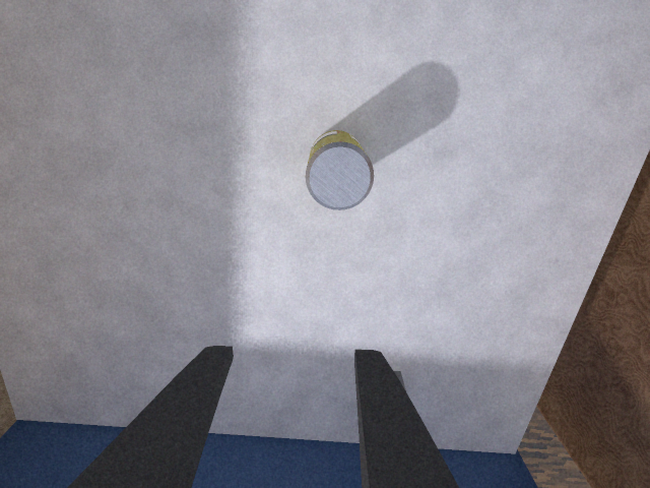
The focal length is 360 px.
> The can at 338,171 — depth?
About 13.3 inches
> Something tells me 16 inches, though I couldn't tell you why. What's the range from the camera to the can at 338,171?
About 13.3 inches
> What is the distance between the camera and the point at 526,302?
About 21.1 inches
